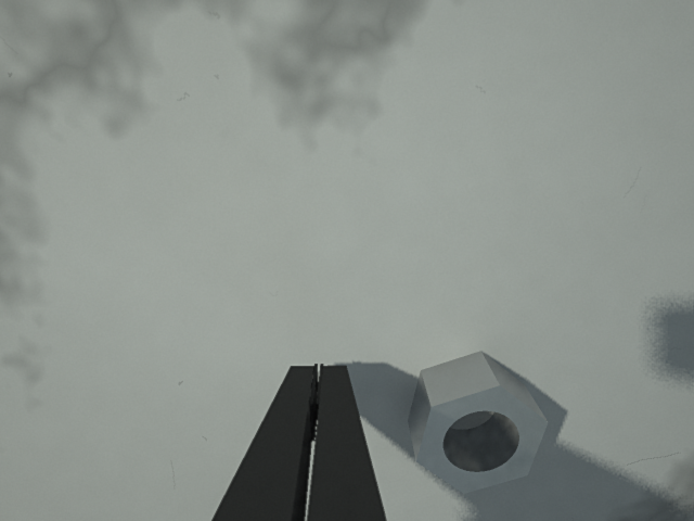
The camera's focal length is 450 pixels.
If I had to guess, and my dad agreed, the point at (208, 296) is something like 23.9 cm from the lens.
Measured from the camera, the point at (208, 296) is 14.9 cm away.
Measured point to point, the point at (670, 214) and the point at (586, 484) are 11.1 cm apart.
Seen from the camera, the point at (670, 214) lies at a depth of 14.1 cm.
